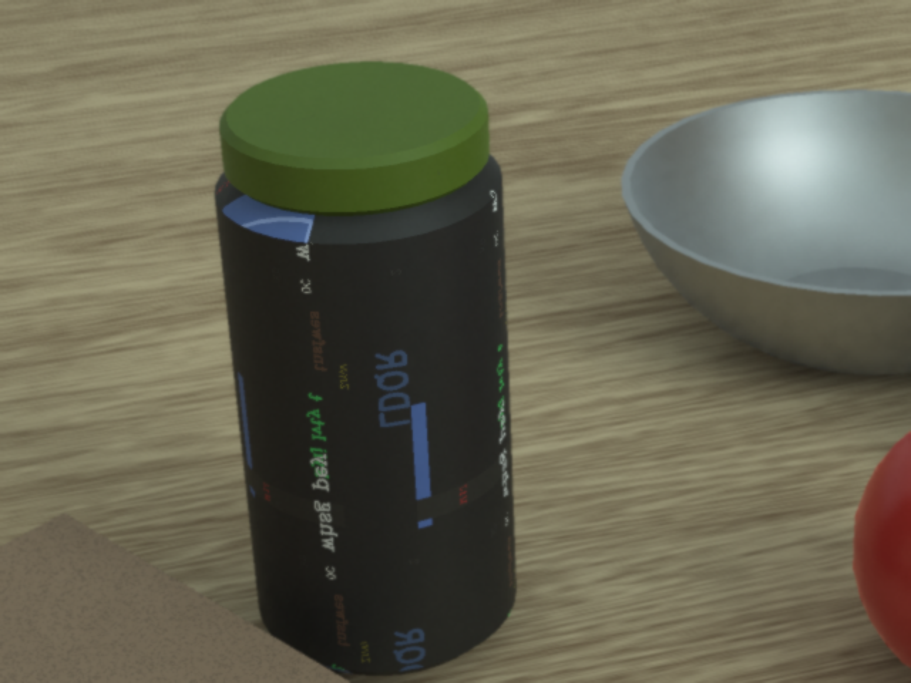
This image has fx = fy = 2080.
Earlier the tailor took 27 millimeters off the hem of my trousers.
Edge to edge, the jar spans 70 millimeters.
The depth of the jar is 508 millimeters.
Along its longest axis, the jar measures 162 millimeters.
